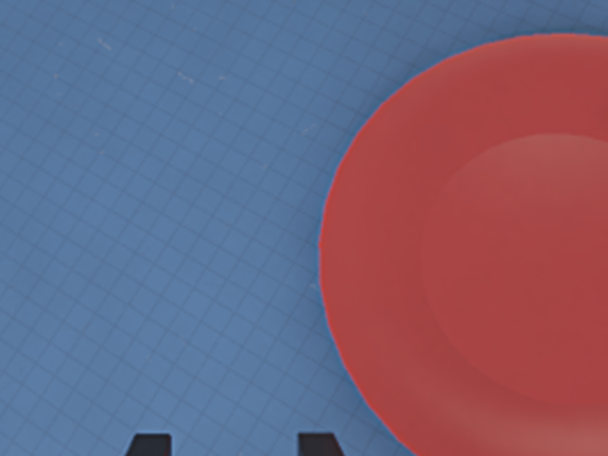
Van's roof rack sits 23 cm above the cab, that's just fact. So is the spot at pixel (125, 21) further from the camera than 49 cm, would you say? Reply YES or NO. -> NO
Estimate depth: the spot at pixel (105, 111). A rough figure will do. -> 35 cm
